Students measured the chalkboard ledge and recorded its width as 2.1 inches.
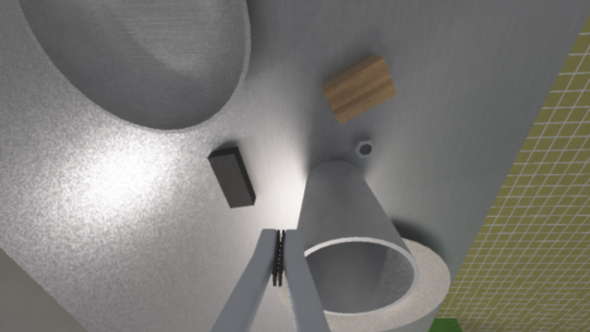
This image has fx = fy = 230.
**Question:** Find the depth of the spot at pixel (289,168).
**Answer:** about 8.7 inches

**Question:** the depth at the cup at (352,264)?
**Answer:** about 7.4 inches

